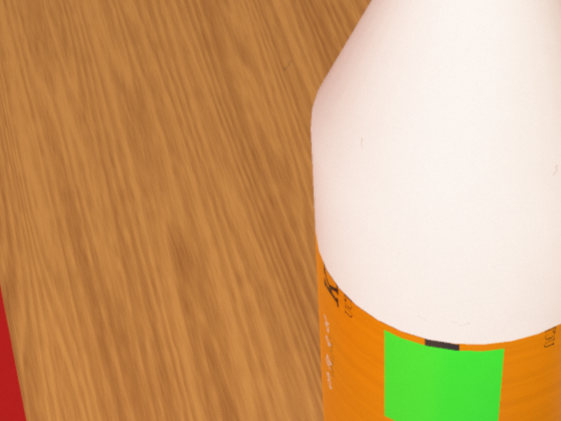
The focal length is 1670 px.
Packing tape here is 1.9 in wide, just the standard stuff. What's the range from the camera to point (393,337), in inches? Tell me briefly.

About 15.7 in.

